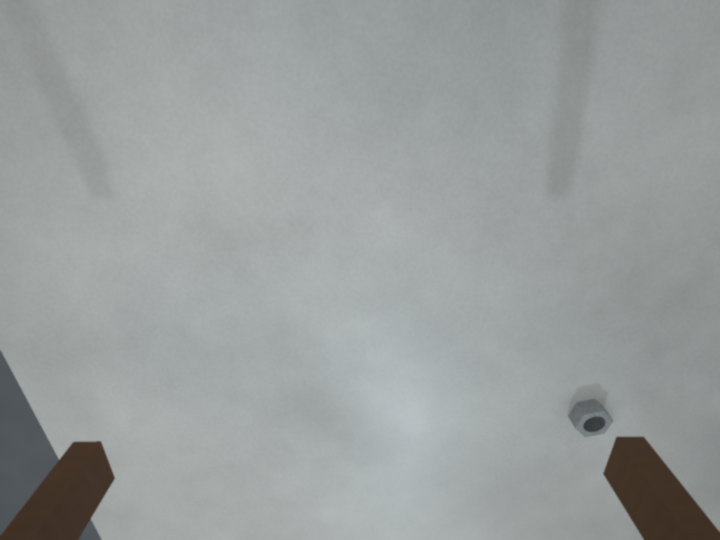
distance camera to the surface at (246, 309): 108 mm
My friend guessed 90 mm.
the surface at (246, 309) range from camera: 108 mm
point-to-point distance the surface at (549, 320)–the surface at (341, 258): 59 mm
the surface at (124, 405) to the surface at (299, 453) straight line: 55 mm
